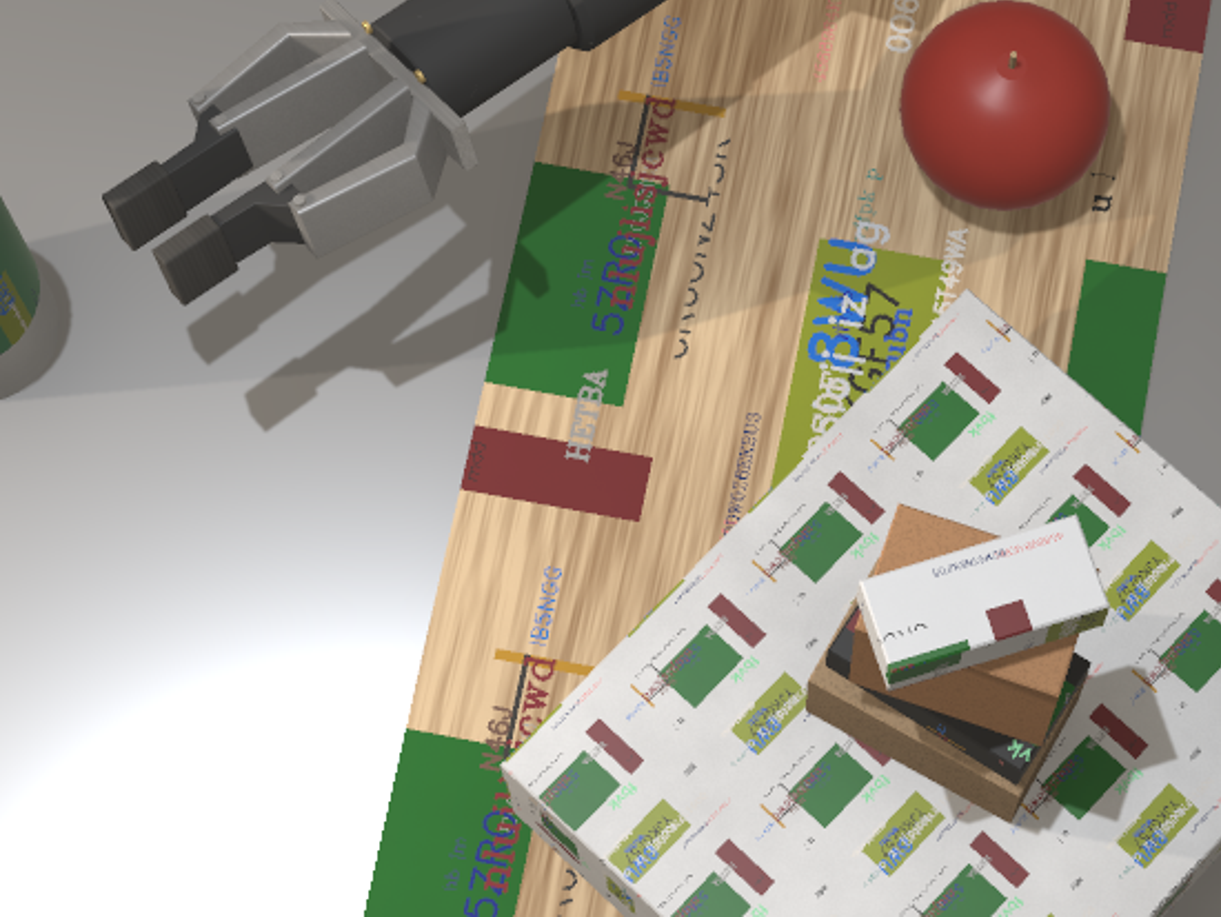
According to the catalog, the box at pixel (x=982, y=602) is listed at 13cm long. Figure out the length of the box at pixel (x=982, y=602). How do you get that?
Real span = 13.0 cm (given)
So the length is 13.0 cm.
